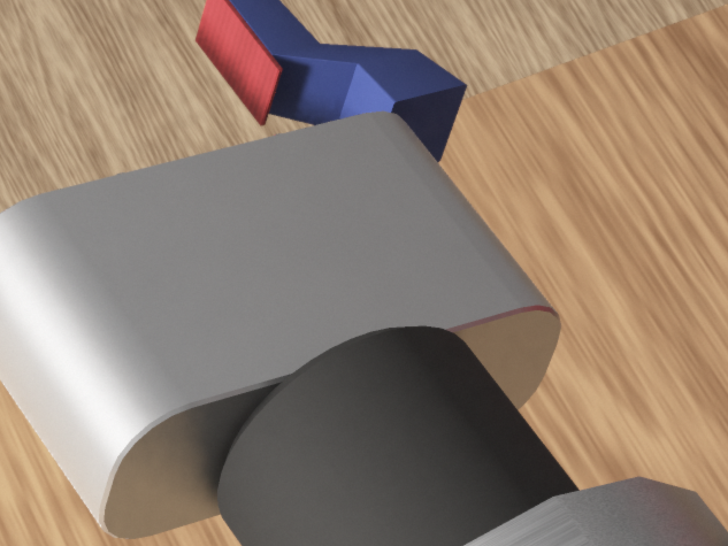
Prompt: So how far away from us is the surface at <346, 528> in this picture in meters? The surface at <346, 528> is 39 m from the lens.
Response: It looks closer to 0.664 m, so I'd double-check that 39 m.

